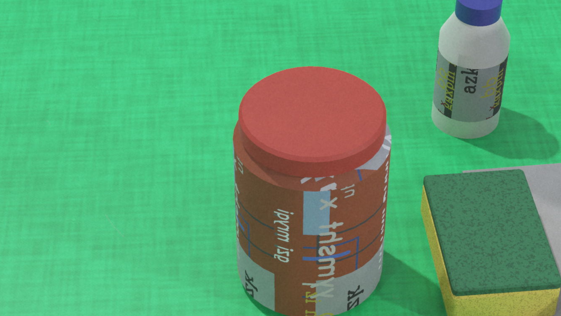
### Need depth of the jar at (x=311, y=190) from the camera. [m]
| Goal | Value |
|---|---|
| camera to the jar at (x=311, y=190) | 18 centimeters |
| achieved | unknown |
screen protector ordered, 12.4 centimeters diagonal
0.693 m

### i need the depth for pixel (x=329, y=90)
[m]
0.725 m

